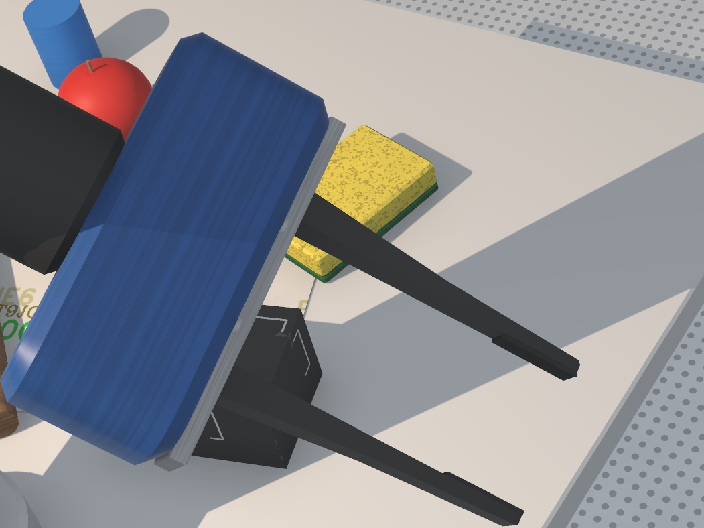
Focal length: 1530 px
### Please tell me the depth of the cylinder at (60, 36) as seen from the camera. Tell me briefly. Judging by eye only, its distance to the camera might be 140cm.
The camera is 117.8cm from the cylinder at (60, 36).

